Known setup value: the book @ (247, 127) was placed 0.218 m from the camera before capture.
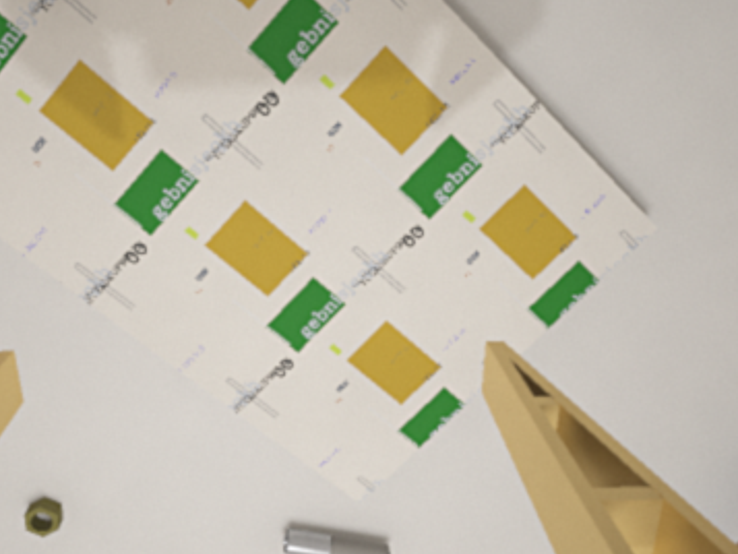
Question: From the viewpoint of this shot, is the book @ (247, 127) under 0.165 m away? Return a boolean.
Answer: false

